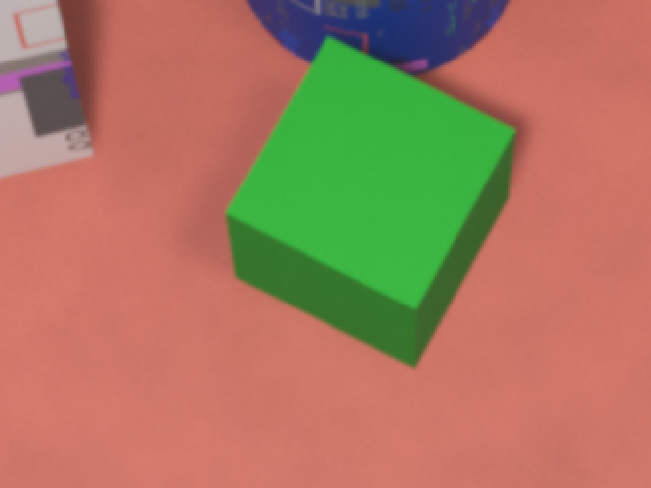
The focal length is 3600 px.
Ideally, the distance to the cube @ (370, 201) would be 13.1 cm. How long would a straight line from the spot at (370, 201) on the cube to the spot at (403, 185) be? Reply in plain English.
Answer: roughly 0.8 cm
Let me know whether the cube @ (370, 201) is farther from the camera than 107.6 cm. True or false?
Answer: false
